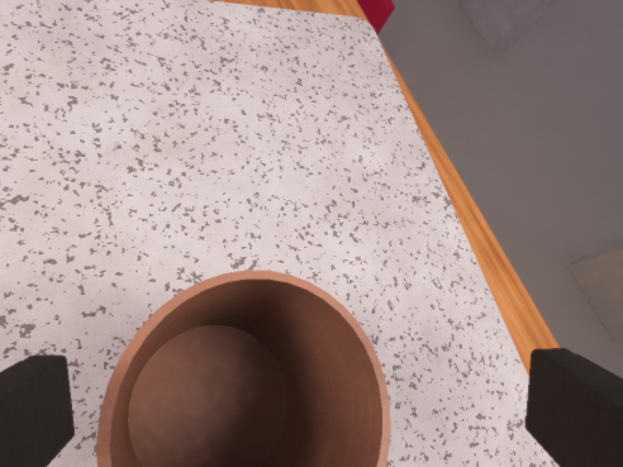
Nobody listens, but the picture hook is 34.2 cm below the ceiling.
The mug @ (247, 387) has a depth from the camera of 20.2 cm.
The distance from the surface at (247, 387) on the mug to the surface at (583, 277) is 185.8 cm.
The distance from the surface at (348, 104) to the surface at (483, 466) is 28.1 cm.
